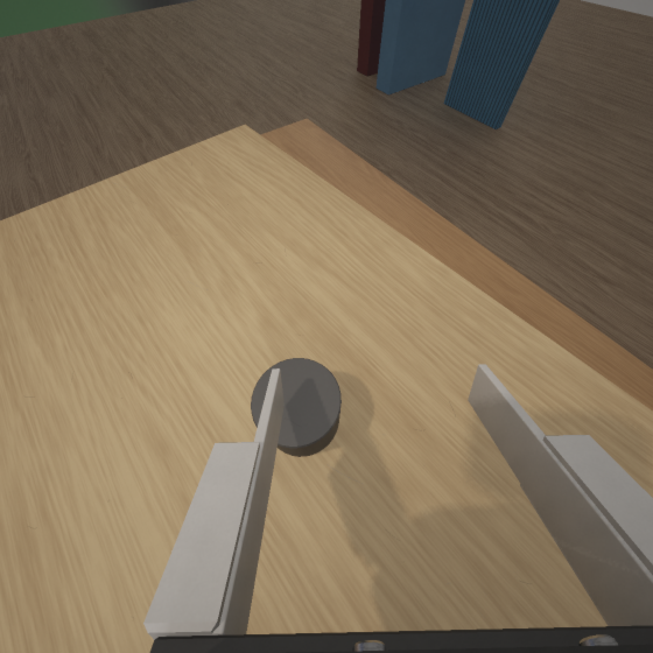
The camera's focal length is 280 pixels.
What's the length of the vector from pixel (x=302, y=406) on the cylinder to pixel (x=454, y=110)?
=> 88.1 in
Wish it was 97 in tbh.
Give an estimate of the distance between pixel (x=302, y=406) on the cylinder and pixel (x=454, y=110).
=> 88.1 in
